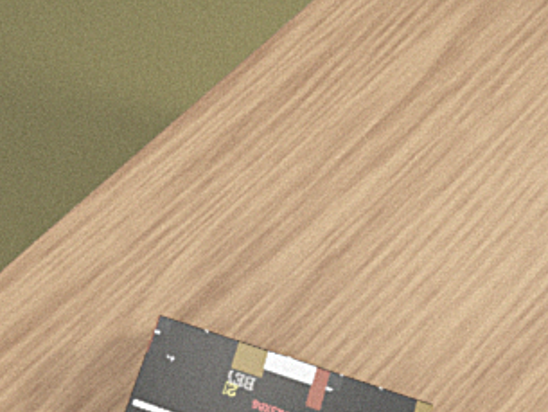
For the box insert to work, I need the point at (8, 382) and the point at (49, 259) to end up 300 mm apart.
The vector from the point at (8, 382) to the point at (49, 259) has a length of 91 mm.
